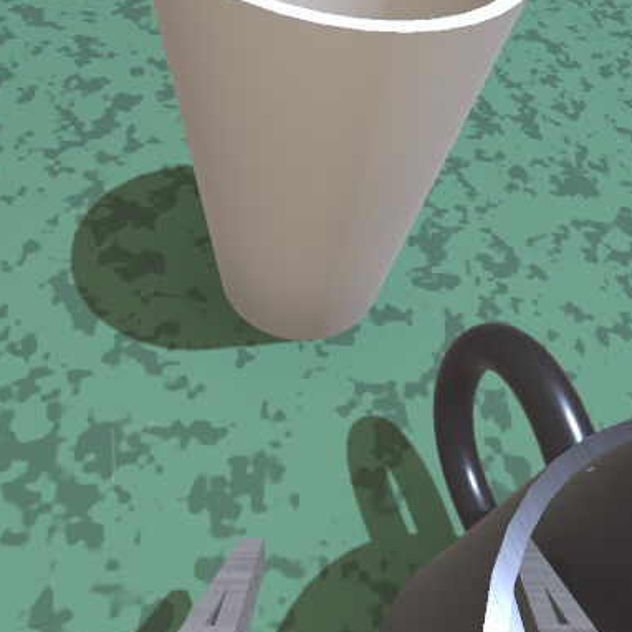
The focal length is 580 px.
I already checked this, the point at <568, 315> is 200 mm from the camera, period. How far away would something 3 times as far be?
600 mm
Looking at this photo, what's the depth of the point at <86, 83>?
242 mm
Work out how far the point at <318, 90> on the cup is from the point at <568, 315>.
140 mm
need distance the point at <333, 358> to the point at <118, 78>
152 mm
